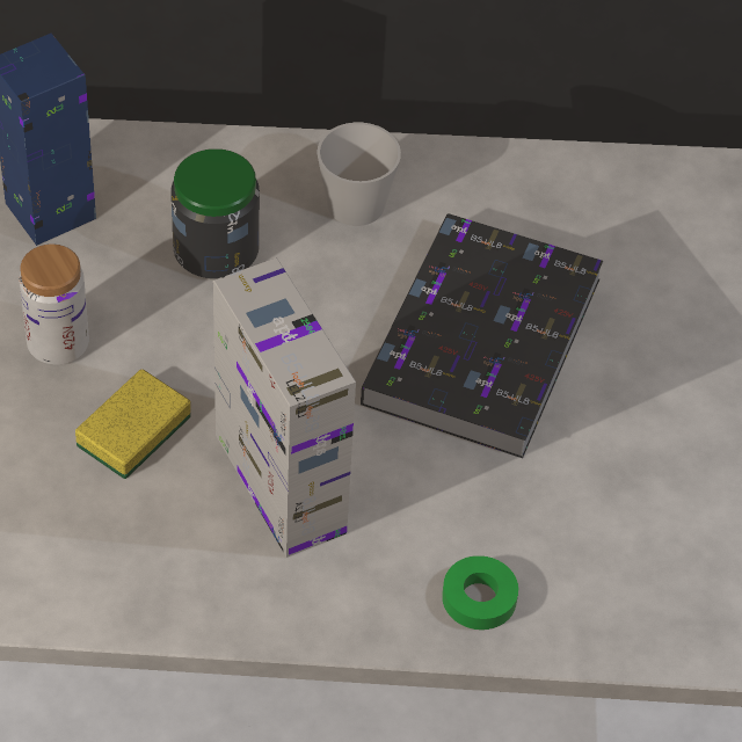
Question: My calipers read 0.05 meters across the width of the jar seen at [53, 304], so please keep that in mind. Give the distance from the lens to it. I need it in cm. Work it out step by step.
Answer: Actual size ≈ 5.0 cm (from the question)
Opposite edges: (22, 307), (85, 301)
Apparent size = √((85 - 22)² + (307 - 301)²) = 63 px
Focal length ≈ 2320 px
Depth = focal length × actual size / apparent size = 2320 × 5.0 / 63 = 184.1 cm
